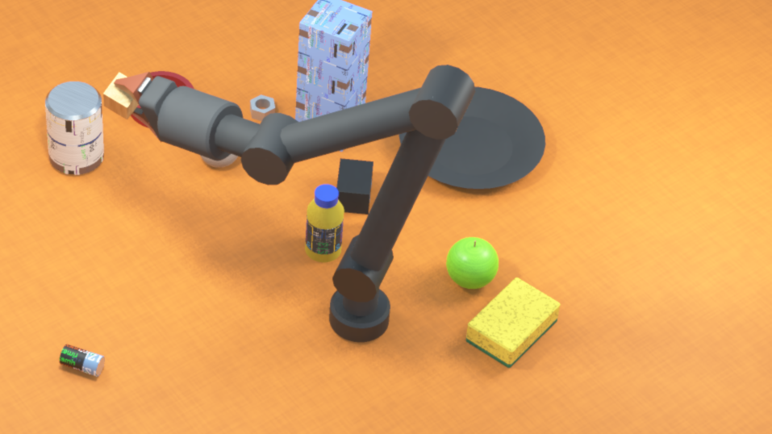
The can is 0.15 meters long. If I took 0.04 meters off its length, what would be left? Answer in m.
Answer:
0.11
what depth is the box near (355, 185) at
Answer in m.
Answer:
3.49
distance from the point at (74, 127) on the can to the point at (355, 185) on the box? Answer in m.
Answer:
0.45
